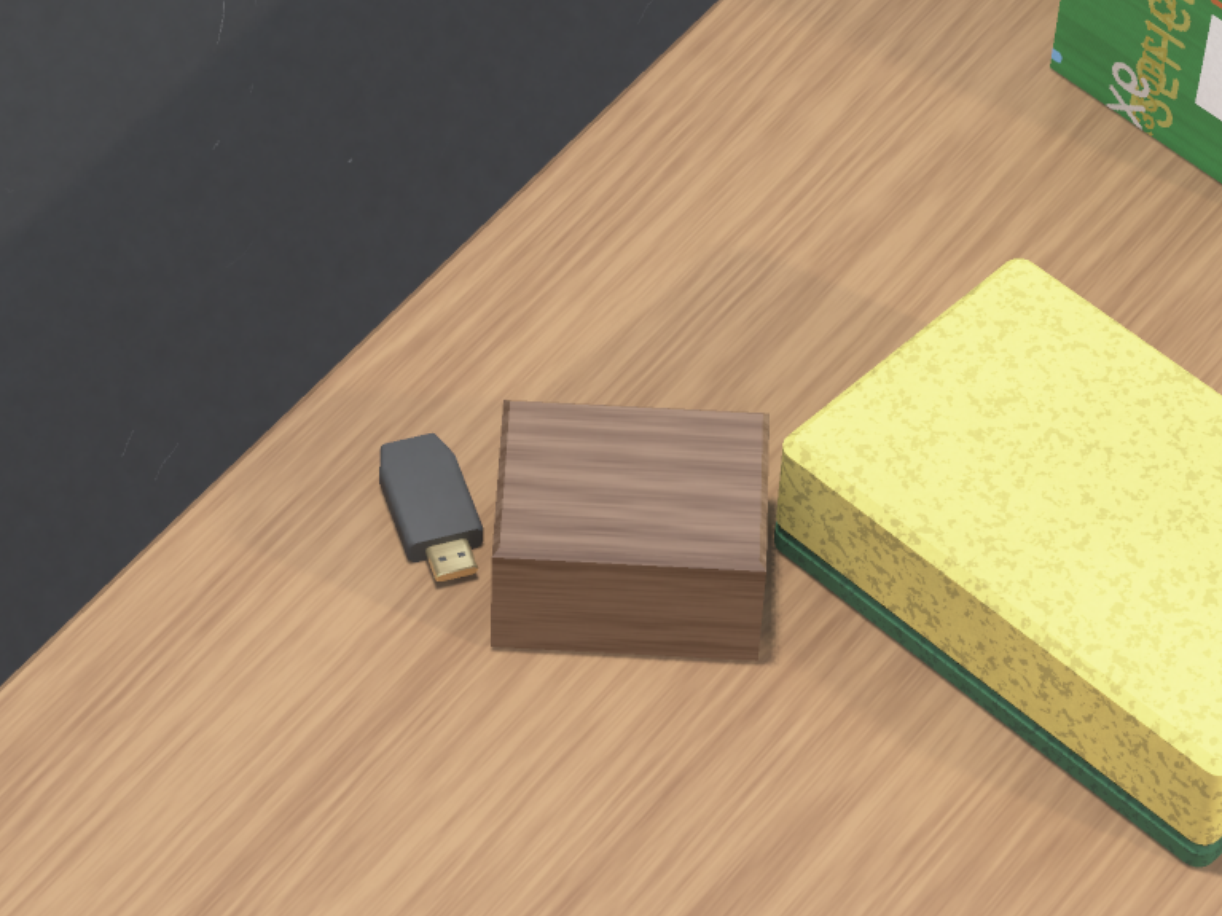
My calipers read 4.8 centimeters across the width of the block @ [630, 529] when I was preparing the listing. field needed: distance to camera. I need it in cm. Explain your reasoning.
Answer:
Real size ≈ 4.8 cm (given)
Edges: (493, 523), (766, 537)
Size in the image = sqrt((766 - 493)^2 + (537 - 523)^2) = 273 px
Focal length ≈ 4340 px
Distance from the camera = focal length * real size / size in the image = 4340 * 4.8 / 273 = 76.3 cm
